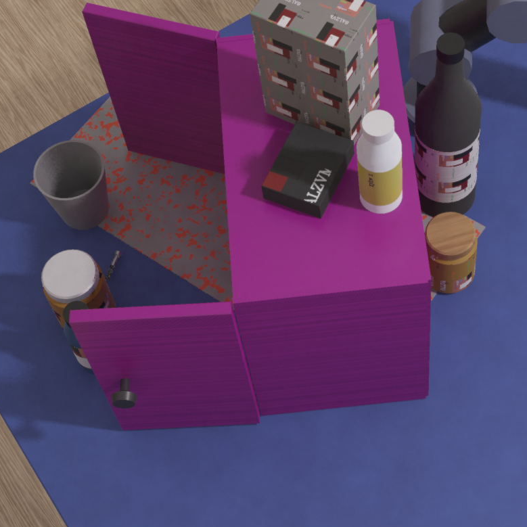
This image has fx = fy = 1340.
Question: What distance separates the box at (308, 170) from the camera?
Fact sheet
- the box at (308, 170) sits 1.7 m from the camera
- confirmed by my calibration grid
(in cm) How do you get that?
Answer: Depth = 170.0 cm (given)
No estimate is needed, so the answer is 170.0 cm.
